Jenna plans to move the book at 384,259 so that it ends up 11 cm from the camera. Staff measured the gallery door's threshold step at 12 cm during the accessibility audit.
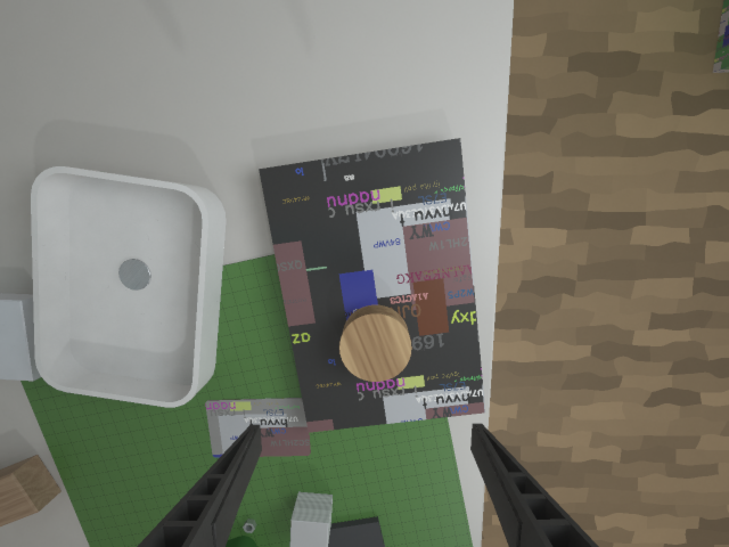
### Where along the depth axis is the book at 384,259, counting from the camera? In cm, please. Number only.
26.1

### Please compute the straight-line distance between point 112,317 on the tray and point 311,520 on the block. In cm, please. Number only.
22.9

